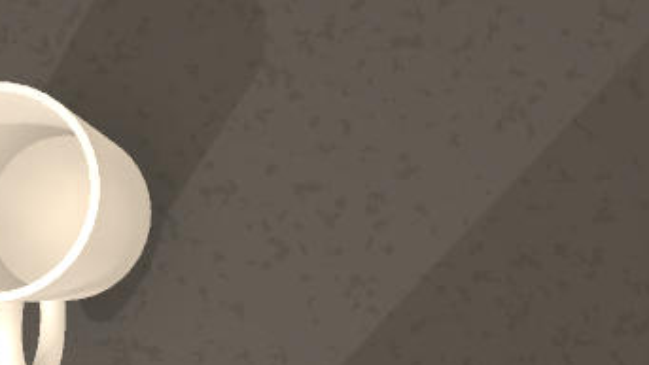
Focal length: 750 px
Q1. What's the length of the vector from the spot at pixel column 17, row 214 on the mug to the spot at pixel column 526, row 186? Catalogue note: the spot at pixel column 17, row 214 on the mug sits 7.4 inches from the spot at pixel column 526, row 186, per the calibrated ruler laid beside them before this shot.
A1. 7.4 inches

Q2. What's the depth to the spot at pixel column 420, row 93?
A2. approx. 11.3 inches

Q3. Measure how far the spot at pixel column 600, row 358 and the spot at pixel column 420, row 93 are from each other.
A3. approx. 4.4 inches

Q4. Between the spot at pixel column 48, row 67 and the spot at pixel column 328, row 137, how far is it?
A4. approx. 4.4 inches

